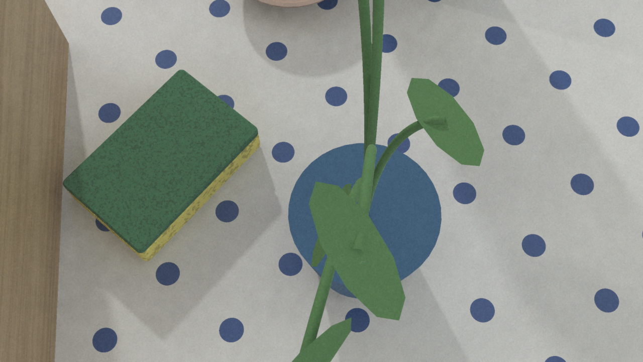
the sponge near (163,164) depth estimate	52.2 cm
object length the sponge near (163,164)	11 cm
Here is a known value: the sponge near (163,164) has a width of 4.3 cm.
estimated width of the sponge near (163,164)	4.3 cm
